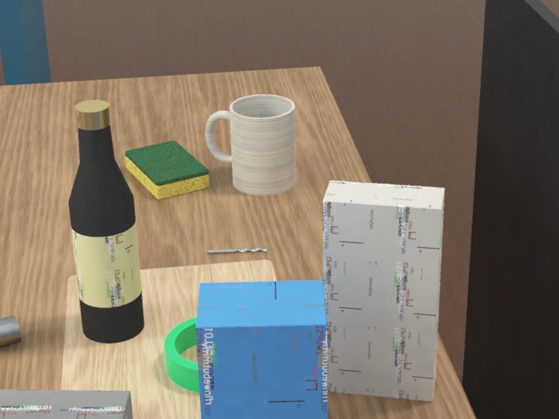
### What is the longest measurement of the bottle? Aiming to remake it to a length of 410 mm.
About 236 mm.

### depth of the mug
About 1378 mm.

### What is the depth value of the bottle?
About 1077 mm.

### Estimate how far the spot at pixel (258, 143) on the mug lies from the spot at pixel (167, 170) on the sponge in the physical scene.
About 121 mm.

